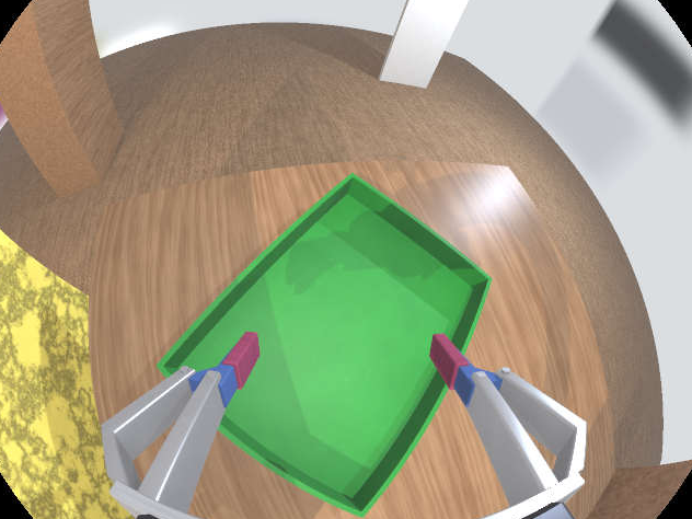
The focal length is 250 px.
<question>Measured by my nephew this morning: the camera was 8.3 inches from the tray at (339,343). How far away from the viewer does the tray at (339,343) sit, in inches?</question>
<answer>8.3 inches</answer>
